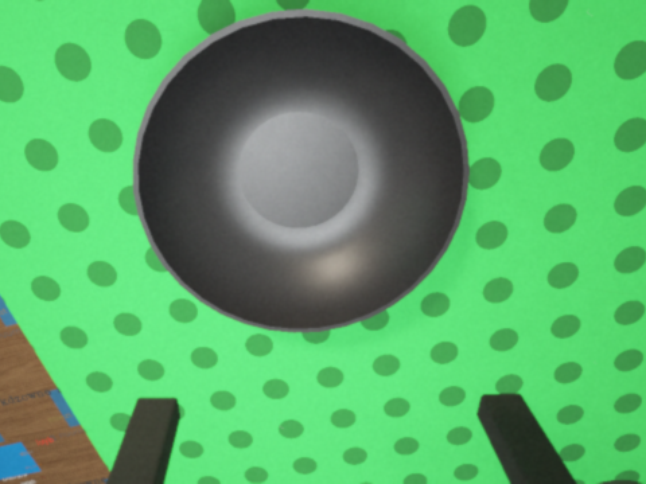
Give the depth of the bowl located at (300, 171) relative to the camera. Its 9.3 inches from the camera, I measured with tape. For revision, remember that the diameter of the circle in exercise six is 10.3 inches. 9.3 inches.
